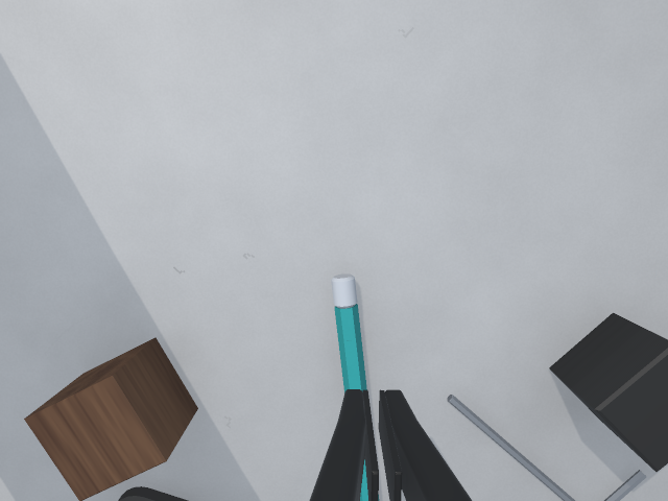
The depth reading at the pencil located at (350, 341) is 153 mm.
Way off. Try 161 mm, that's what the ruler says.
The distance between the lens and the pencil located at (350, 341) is 161 mm.
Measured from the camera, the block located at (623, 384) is 138 mm away.
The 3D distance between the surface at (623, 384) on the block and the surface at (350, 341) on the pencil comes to 91 mm.
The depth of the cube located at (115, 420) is 139 mm.
